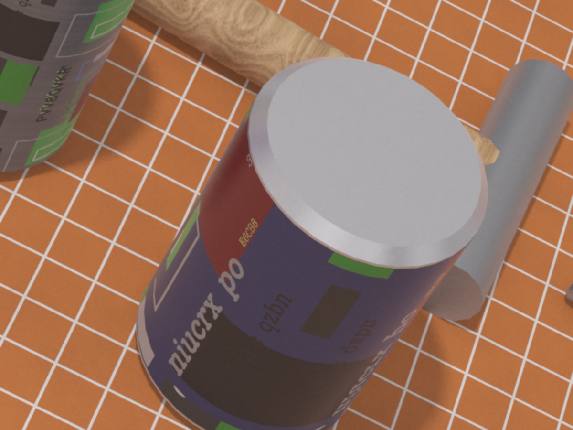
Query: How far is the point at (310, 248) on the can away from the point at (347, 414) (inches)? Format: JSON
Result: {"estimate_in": 4.6}
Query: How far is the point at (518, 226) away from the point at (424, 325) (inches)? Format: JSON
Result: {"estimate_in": 2.1}
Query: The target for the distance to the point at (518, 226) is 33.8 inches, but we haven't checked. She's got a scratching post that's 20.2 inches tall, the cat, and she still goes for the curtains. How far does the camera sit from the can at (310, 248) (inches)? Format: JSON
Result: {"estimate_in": 25.7}
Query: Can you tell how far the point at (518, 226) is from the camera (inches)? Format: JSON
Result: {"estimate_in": 31.9}
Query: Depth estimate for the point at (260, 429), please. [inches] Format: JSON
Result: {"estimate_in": 28.4}
